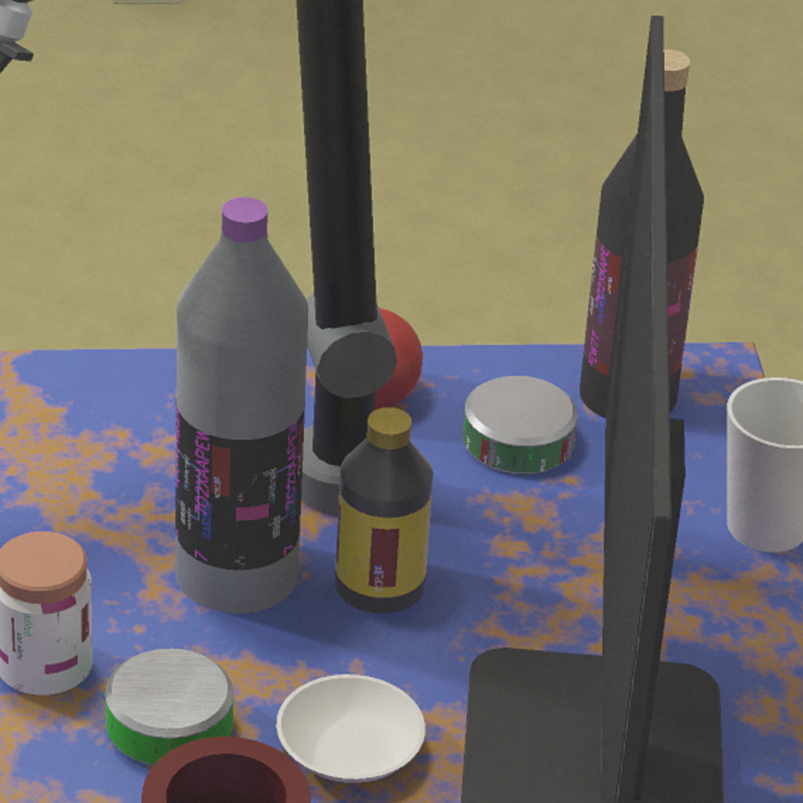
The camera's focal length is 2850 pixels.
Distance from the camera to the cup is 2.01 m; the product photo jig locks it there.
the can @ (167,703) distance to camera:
1.87 m
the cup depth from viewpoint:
2.01 m
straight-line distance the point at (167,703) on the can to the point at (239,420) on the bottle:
0.19 m
